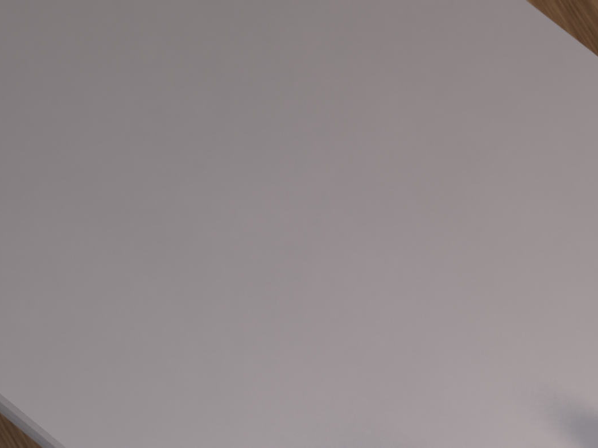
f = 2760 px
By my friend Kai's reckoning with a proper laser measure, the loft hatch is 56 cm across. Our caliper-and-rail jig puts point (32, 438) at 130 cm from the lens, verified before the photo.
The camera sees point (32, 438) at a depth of 130 cm.
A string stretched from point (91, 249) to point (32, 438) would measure 46 cm.
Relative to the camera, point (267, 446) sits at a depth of 85 cm.
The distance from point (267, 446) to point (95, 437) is 5 cm.
